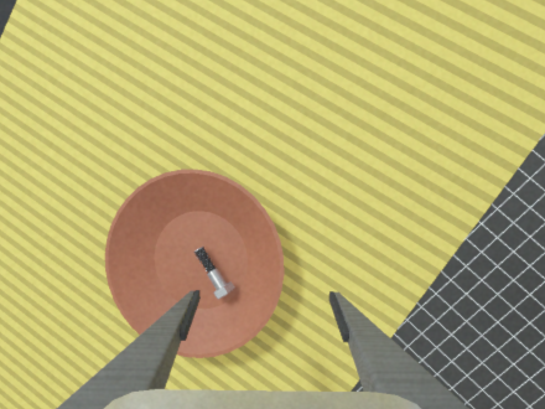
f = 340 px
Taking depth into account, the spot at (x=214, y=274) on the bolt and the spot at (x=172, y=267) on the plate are 4.3 centimeters apart.
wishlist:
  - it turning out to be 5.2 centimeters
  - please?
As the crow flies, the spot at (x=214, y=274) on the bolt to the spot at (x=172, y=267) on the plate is 4.3 centimeters.
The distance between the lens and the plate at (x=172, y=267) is 27.7 centimeters.
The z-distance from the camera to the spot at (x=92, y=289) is 29.4 centimeters.
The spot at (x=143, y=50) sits 28.4 centimeters from the camera.
